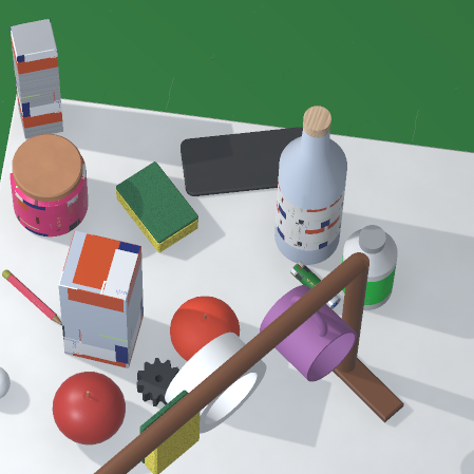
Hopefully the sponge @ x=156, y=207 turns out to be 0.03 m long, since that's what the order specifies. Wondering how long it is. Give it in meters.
0.1 m

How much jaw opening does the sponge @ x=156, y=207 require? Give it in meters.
0.06 m

